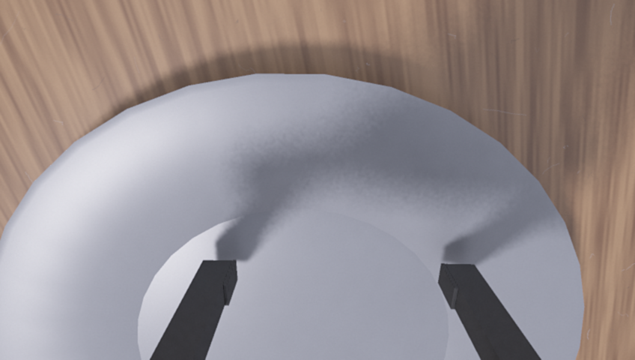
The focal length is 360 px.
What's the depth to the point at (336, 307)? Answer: That's 17.2 cm.
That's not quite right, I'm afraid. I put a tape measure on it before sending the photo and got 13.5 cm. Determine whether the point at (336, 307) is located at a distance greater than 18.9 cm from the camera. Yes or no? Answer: No
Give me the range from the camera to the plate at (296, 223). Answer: The depth is 12.2 cm.
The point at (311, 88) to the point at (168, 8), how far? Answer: It comes to 4.7 cm.
